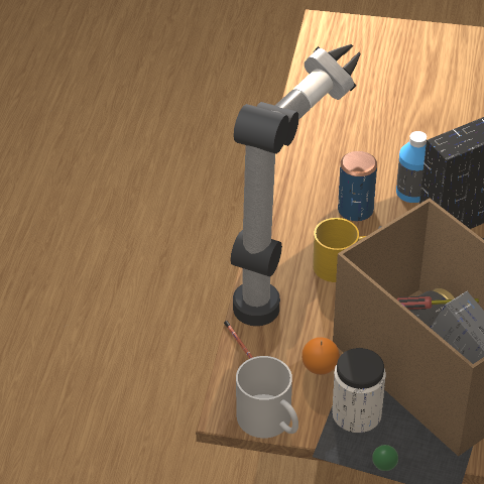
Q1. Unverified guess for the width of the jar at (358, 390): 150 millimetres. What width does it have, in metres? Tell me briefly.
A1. Roughly 0.08 m.

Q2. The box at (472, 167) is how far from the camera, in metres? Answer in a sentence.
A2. Its depth is about 2.51 m.

